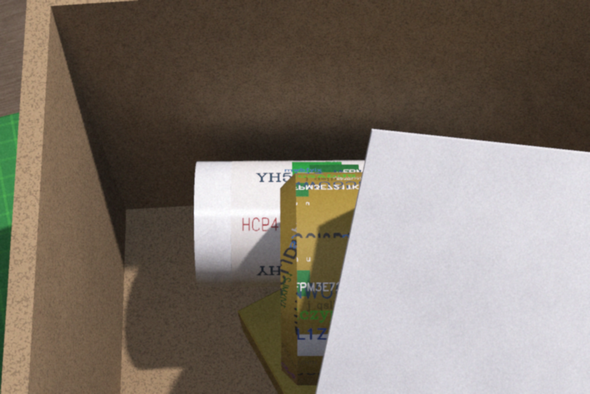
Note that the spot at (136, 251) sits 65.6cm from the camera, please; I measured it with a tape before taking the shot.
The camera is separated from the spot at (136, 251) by 65.6cm.
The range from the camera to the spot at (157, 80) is 58.3cm.
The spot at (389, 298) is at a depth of 47.6cm.
